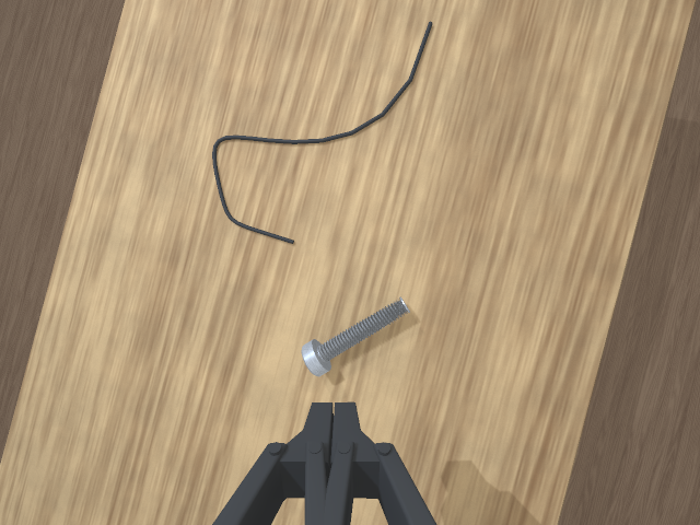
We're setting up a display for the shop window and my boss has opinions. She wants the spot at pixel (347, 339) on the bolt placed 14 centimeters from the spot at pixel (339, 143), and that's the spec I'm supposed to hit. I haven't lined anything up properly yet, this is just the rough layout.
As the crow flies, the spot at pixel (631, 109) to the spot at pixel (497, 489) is 33.7 centimeters.
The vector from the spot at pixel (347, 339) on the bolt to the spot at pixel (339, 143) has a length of 18 centimeters.
